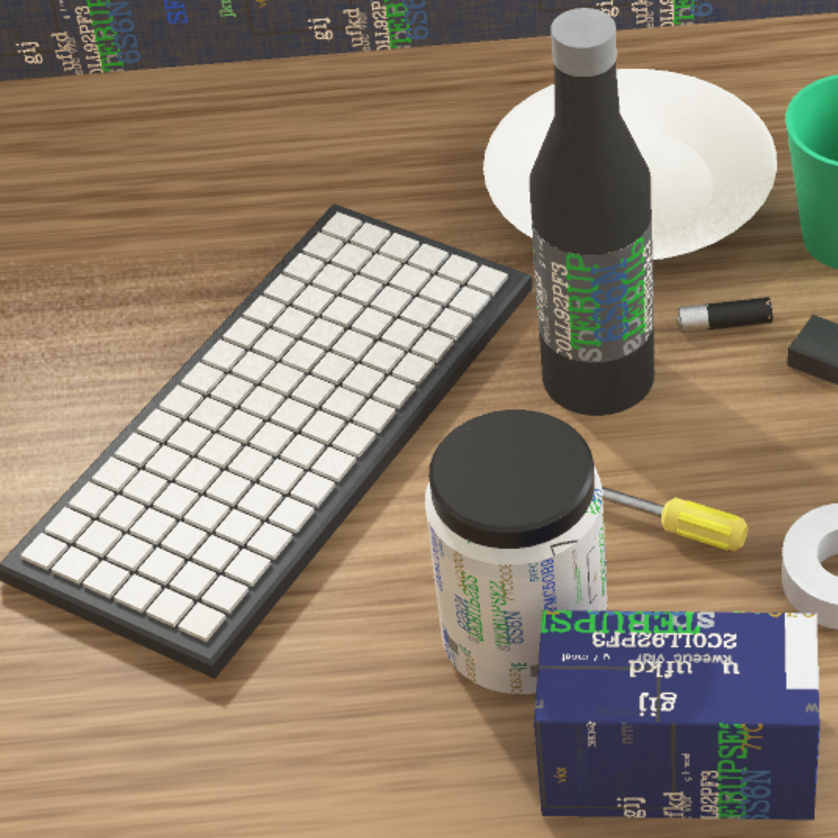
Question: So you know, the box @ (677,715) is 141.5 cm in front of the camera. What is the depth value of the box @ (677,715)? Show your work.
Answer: Depth = 141.5 cm (given)
So the depth is 141.5 cm.
